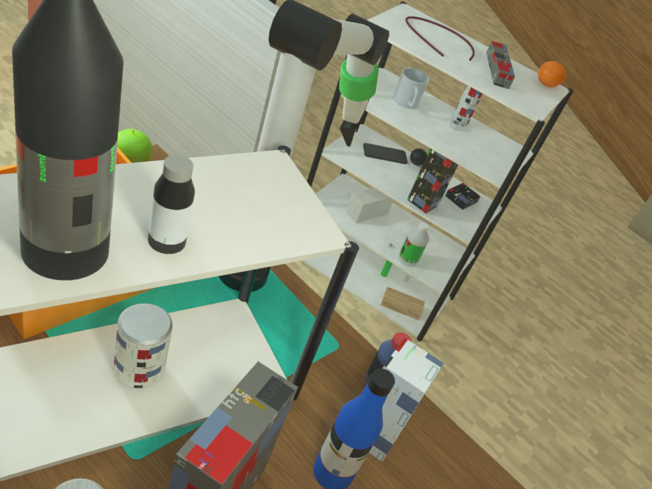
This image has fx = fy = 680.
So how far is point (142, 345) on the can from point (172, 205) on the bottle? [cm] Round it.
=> ~29 cm
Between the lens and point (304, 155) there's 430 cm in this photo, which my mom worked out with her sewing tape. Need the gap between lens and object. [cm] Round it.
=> 430 cm
